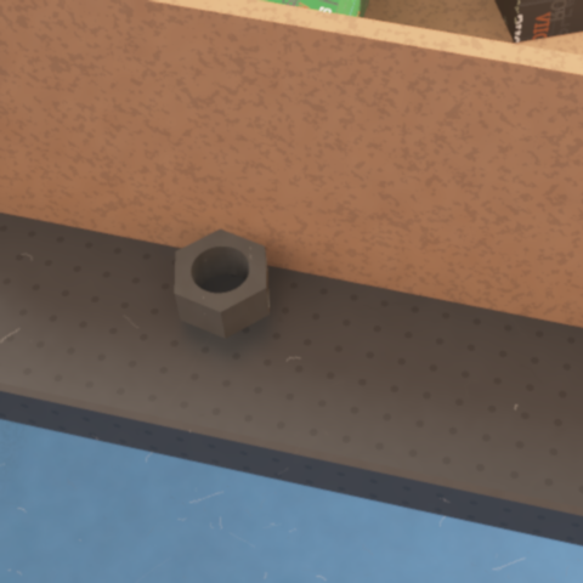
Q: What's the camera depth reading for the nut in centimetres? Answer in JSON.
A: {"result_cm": 41}
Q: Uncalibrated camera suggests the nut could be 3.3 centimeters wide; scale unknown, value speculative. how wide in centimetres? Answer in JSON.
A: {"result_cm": 3.2}
